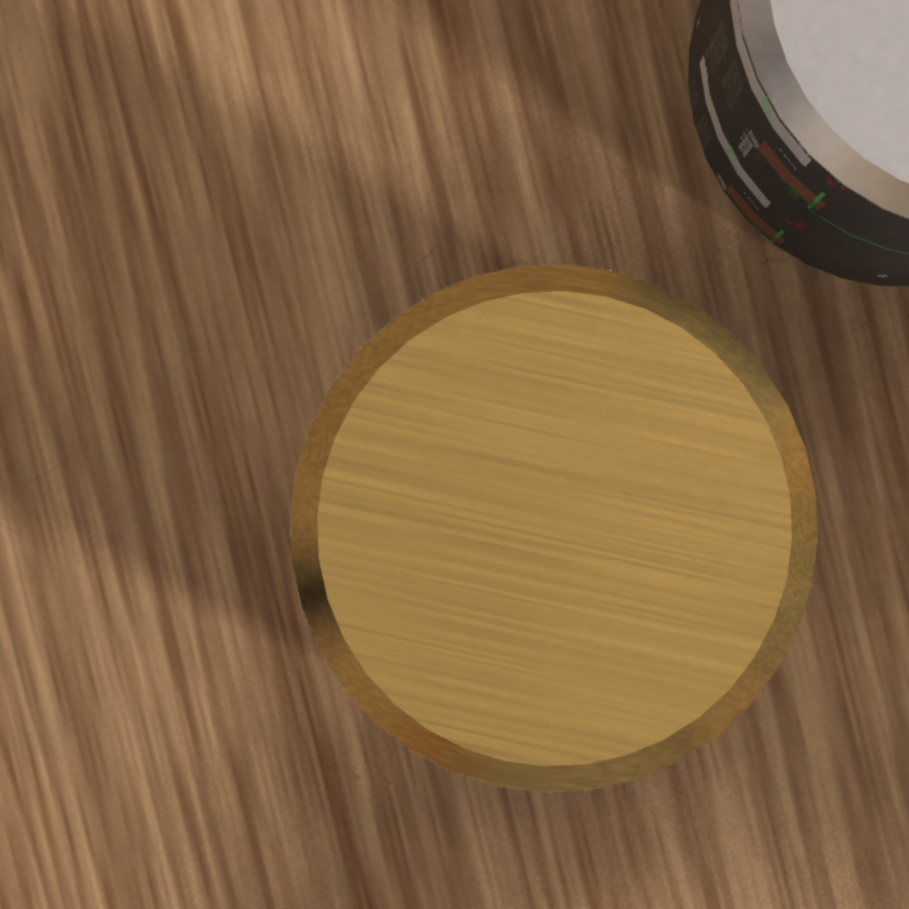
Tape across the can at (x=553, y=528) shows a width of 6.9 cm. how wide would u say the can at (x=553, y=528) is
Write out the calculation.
True size: about 6.9 cm (as stated)
So the width is 6.9 cm.
